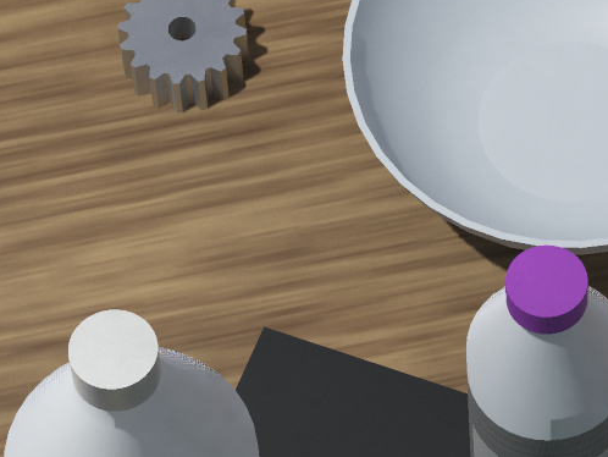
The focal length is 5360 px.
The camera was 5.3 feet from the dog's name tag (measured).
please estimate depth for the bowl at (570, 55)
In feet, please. 7.2 feet.
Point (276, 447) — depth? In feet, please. 6.9 feet.
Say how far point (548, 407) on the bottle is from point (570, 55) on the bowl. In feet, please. 0.8 feet.
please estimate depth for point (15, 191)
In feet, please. 7.1 feet.
